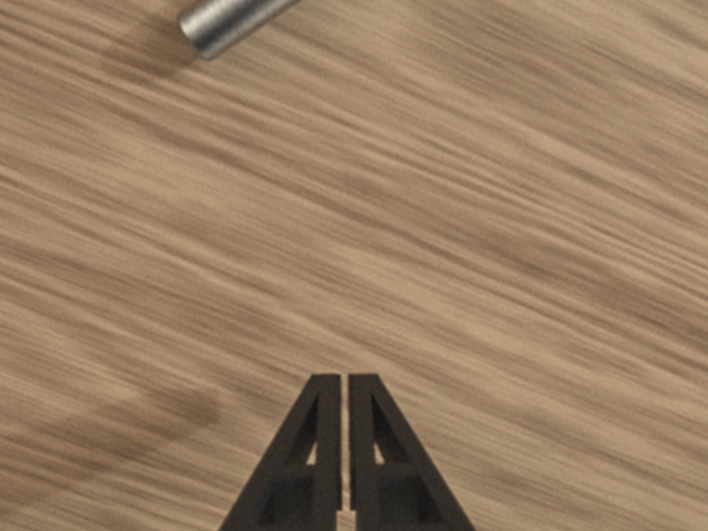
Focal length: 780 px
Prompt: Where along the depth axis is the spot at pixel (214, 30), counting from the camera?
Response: 4 in

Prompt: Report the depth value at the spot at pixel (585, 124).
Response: 4.6 in

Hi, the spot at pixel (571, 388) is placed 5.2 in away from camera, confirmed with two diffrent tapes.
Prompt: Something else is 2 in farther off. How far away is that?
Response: 7.2 in

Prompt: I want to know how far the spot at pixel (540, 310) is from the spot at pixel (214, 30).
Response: 2.6 in

